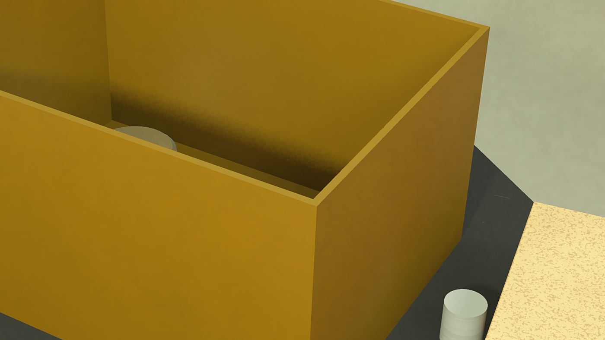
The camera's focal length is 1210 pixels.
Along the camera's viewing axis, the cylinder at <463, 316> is 97.1 cm out.
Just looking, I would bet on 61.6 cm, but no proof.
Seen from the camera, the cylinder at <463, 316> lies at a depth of 97.1 cm.
